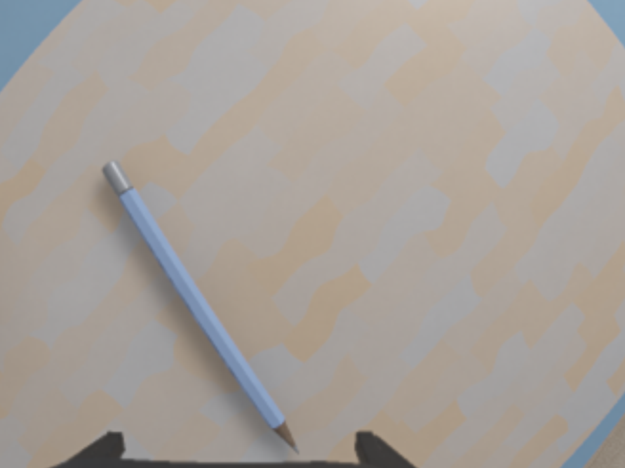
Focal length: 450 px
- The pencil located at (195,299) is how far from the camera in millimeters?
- 164 millimeters.
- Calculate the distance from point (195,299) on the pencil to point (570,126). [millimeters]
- 184 millimeters.
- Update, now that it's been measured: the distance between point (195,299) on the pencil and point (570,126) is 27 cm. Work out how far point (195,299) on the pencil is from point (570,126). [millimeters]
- 270 millimeters.
